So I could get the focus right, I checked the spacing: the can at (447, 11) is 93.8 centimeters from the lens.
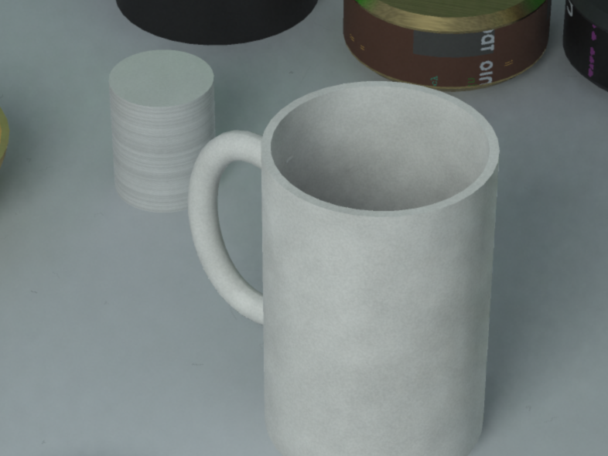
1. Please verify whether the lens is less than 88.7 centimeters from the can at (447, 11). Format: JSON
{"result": false}
